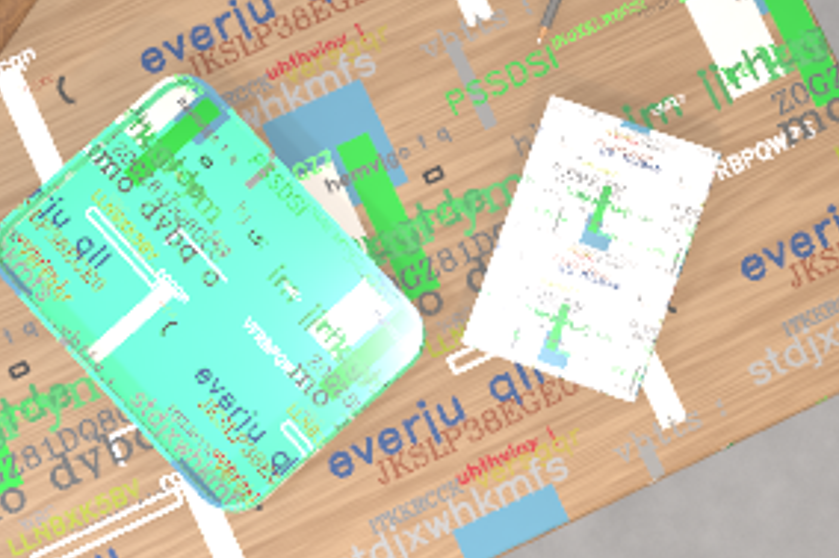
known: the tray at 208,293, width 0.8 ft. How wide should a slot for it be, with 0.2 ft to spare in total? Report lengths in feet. 1 ft
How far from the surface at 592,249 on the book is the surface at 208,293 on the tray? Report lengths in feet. 0.8 ft
